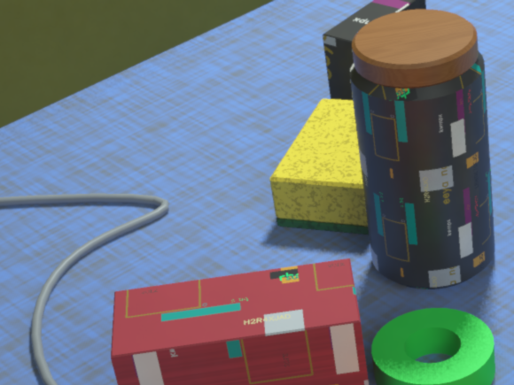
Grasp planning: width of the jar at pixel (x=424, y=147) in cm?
roughly 7.5 cm
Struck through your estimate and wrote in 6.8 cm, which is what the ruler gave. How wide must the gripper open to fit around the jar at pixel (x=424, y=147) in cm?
6.8 cm wide.
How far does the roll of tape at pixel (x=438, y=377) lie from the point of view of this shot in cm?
The camera is 72.8 cm from the roll of tape at pixel (x=438, y=377).
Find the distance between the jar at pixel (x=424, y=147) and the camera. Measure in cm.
75.4 cm.
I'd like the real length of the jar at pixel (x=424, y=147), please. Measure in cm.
It's 14.9 cm long.
